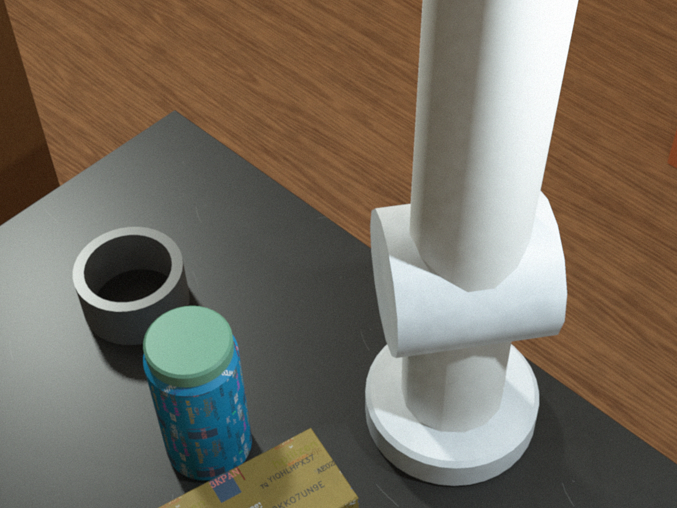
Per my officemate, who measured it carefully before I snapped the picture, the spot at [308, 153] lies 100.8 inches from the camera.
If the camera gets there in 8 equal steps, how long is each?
12.6 inches.
